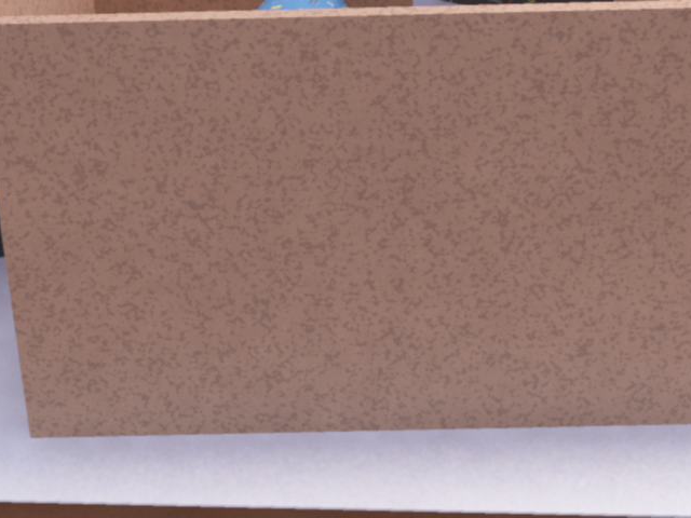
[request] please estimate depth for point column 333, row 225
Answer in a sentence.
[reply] It's roughly 40.9 inches from the lens.
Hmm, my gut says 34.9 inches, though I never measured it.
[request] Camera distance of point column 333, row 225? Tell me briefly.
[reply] Estimated at 40.9 inches.
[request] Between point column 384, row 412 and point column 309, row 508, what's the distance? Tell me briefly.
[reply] Somewhere around 2.6 inches.
